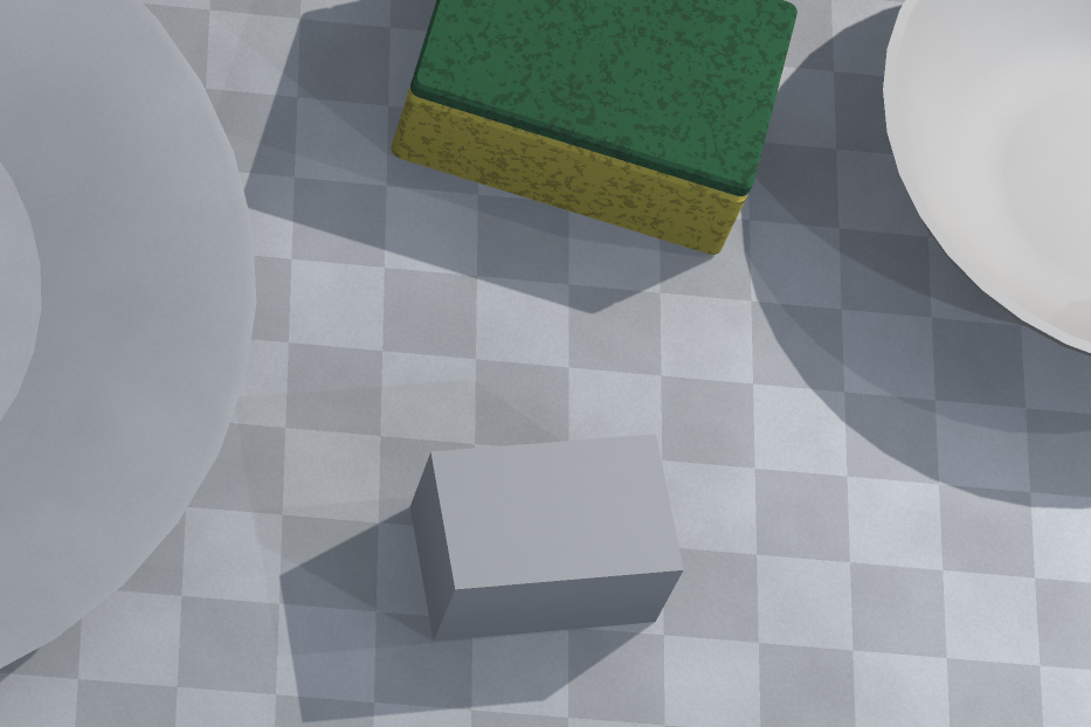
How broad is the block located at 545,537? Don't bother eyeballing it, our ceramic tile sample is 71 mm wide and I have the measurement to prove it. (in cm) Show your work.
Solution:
Depth: about 99.8 cm
Endpoints: (417, 547), (673, 525)
Span in the image = sqrt((673 - 417)^2 + (547 - 525)^2) = 257 px
Focal length: about 4000 px
Actual span = depth * span in the image / focal length = 99.8 * 257 / 4000 = 6.4 cm
